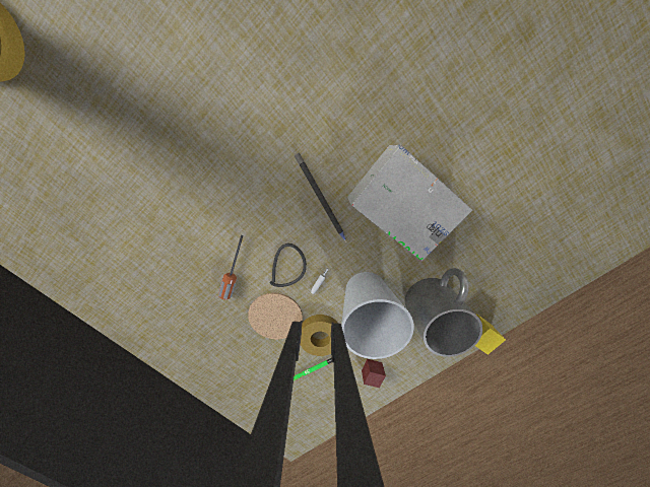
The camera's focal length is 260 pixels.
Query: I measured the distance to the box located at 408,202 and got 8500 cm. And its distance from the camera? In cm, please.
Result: Roughly 30 cm. The 8500 cm figure must have the wrong number or unit.
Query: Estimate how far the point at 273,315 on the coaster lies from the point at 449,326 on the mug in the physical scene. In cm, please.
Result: about 27.4 cm
